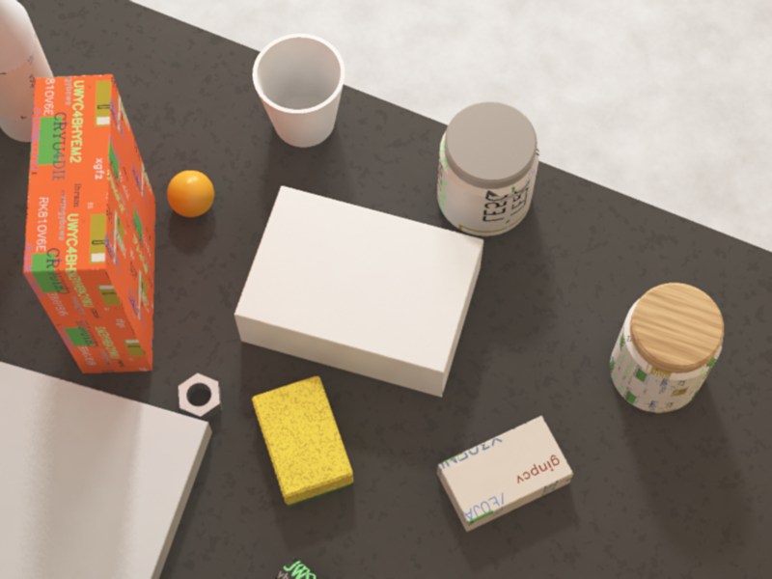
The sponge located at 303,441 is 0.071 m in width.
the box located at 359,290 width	0.223 m
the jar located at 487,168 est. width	0.1 m
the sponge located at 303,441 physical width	0.071 m
